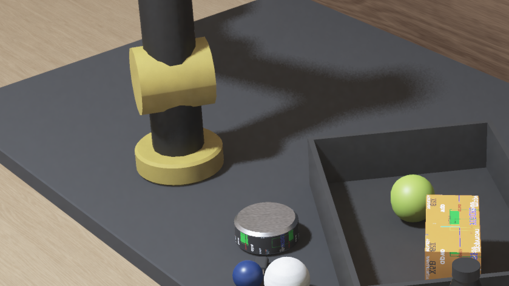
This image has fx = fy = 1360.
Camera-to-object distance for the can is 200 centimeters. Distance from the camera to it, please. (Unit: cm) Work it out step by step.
Depth = 200.0 cm, as given
There's nothing to calculate: the depth is 200.0 cm.
